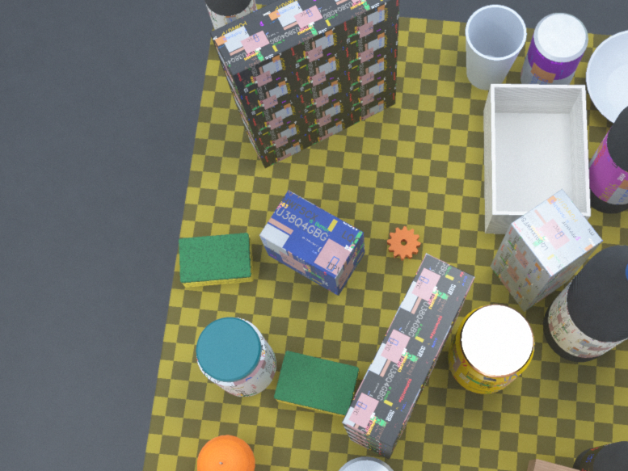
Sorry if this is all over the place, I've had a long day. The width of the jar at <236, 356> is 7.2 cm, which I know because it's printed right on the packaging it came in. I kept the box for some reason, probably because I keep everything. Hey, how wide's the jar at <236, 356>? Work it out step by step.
Real size ≈ 7.2 cm (from the question)
Answer: 7.2 cm
